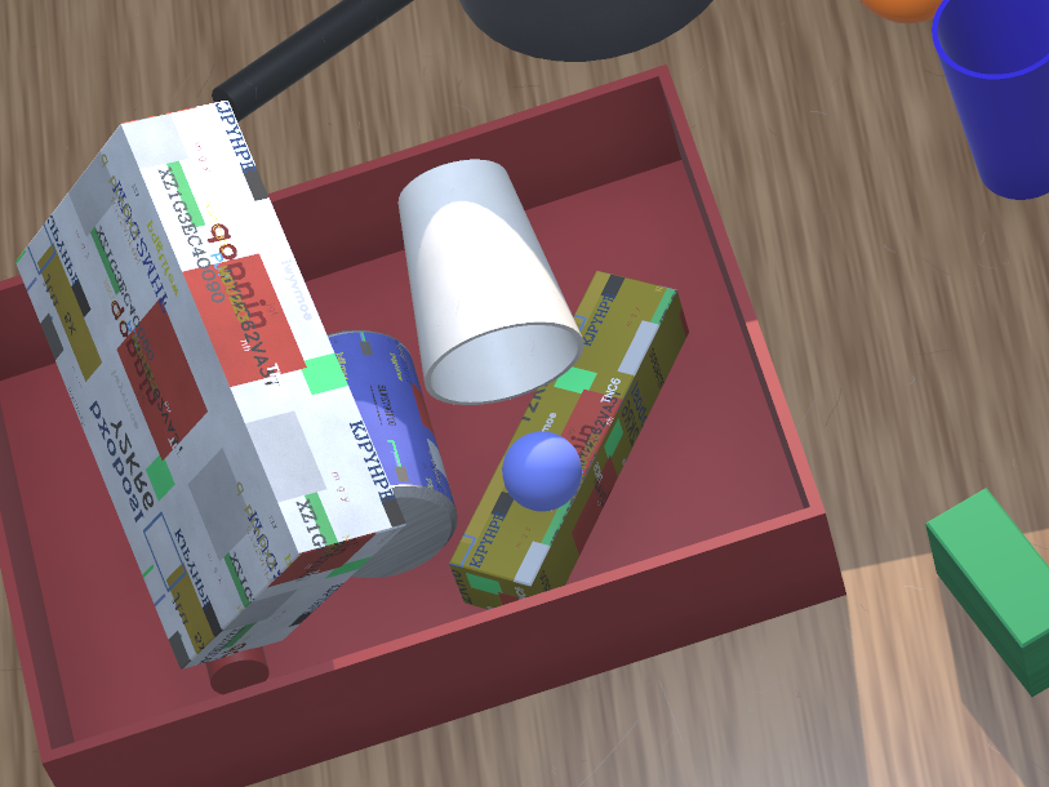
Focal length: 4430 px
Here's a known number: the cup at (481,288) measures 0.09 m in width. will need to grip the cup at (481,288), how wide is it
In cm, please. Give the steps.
Actual size = 9.0 cm (as stated)
There's nothing to calculate: the width is 9.0 cm.
